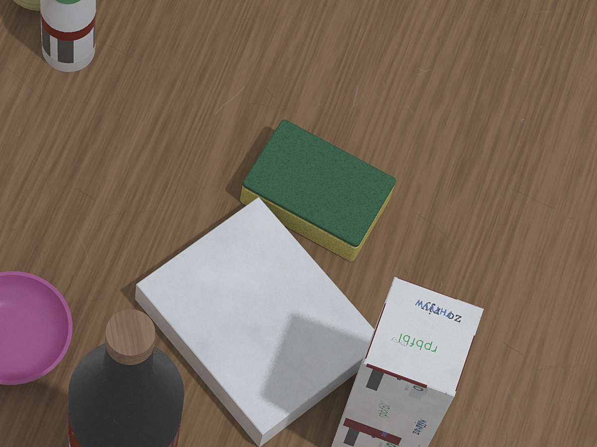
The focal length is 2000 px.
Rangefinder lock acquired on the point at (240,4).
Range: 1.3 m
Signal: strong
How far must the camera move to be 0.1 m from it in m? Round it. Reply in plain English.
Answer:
Going by the figure you gave, it's 1.2 m.
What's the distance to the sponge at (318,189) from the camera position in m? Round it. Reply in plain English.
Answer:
The camera is 1.2 m from the sponge at (318,189).
